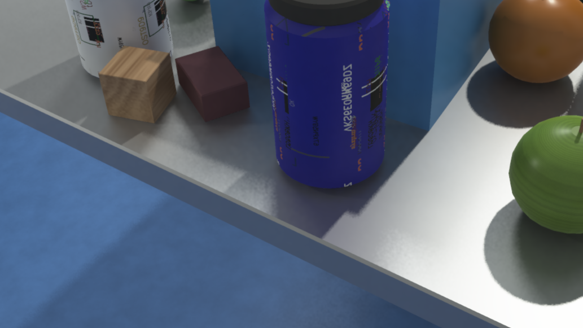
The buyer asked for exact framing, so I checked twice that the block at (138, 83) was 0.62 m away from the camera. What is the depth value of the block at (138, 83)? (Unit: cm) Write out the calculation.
Depth ≈ 62.0 cm (as stated)
There's nothing to calculate: the depth is 62.0 cm.
